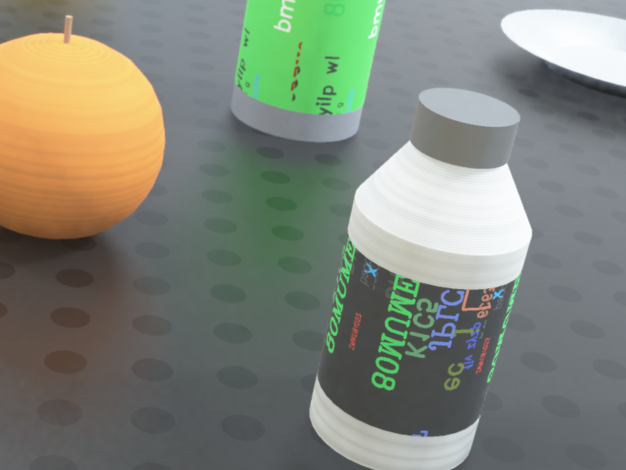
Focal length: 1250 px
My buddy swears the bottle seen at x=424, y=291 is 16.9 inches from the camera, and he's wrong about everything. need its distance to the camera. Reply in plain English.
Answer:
The depth is 14.2 inches.
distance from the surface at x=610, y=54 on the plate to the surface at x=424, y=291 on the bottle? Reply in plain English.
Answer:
Roughly 21.7 inches.
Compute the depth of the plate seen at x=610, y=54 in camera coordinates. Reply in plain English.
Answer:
Estimated at 34 inches.
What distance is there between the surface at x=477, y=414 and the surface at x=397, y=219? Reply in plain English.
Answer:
3 inches
